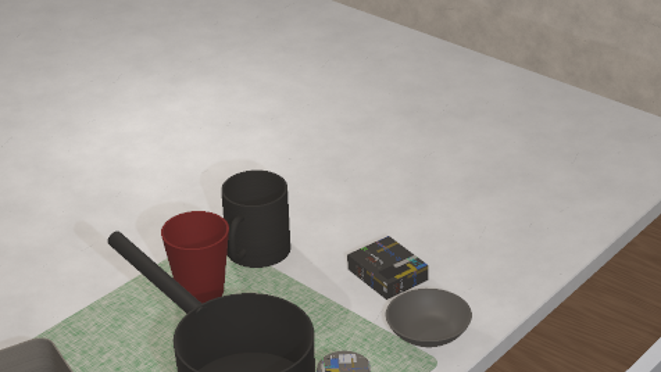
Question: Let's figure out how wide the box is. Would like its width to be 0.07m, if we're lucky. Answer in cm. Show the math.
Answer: Distance ≈ 216.8 cm
Endpoints: (362, 248), (413, 287)
Size in the image = sqrt((413 - 362)^2 + (287 - 248)^2) = 64 px
Focal length ≈ 1610 px
Actual size = distance * size in the image / focal length = 216.8 * 64 / 1610 = 8.6 cm
